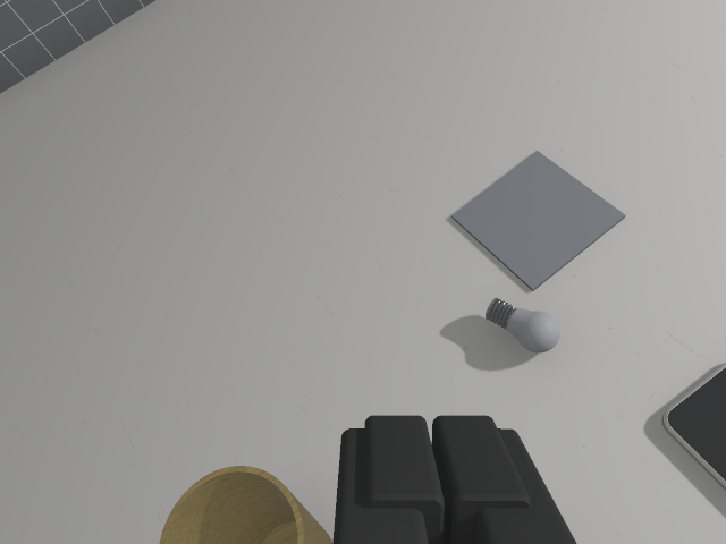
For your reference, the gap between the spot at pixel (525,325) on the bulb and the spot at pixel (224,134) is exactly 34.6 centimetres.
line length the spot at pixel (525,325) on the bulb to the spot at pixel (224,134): 34.6 centimetres
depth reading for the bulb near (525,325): 39.1 centimetres
